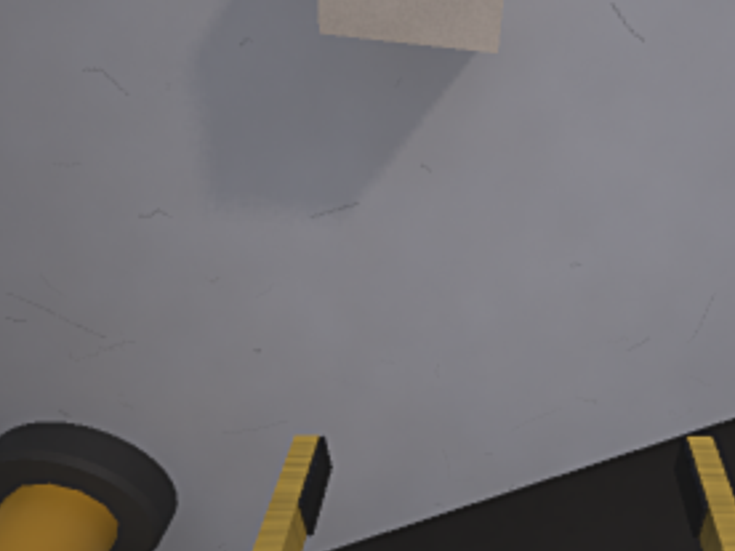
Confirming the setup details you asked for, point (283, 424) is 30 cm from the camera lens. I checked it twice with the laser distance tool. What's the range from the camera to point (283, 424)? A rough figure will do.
30 cm

